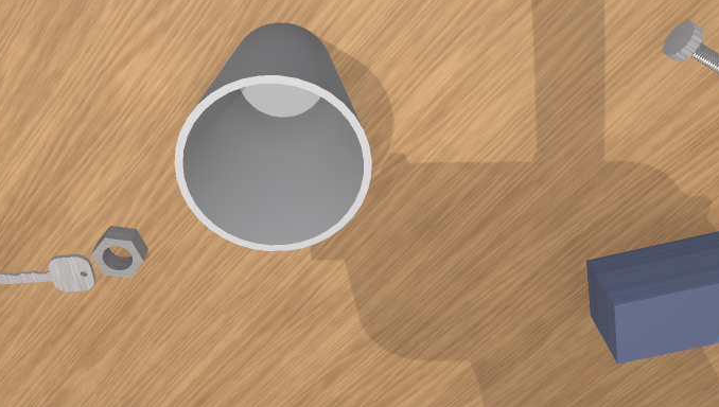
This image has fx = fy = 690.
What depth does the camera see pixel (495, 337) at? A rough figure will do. 45 cm
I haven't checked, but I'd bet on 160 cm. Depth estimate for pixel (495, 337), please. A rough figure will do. 45 cm
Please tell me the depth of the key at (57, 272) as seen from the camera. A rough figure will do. 40 cm
